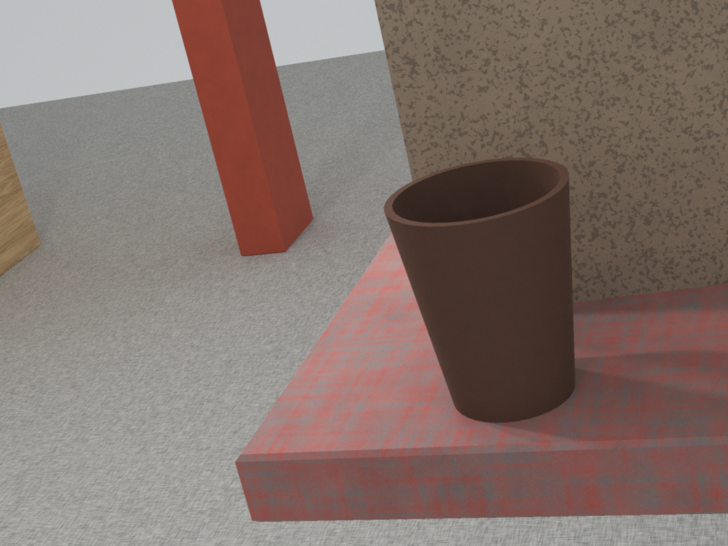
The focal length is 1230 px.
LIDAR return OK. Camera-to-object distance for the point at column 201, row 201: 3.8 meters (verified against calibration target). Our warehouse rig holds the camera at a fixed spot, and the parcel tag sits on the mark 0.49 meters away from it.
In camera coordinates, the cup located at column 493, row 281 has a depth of 0.41 meters.
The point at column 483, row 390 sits 0.434 meters from the camera.
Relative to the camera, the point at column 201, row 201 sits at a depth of 3.8 meters.
